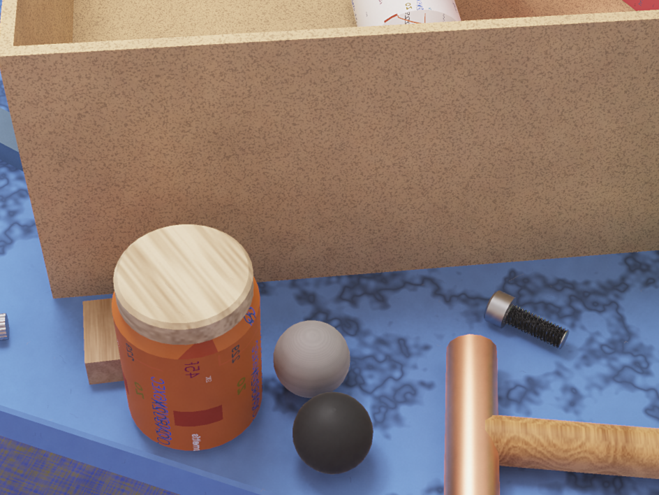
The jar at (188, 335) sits 52 centimeters from the camera.
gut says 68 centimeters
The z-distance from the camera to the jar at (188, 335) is 52 centimeters.
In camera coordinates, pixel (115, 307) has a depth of 54 centimeters.
